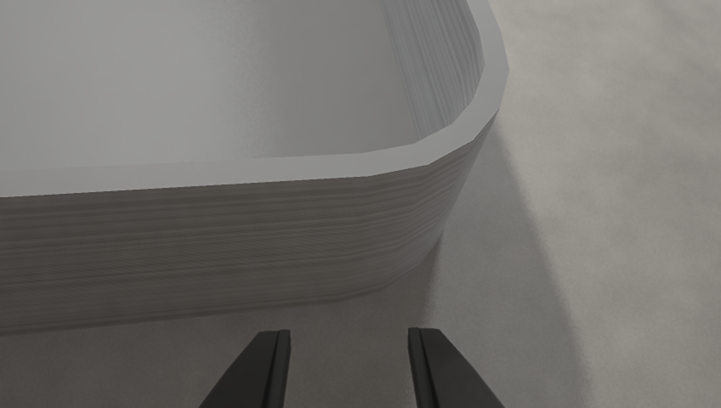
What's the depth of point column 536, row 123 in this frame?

27.2 centimeters

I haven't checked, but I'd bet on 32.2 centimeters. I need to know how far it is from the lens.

27.2 centimeters

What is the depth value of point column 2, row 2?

26.5 centimeters

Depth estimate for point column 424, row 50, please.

23.9 centimeters

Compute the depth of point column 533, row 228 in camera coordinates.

24 centimeters

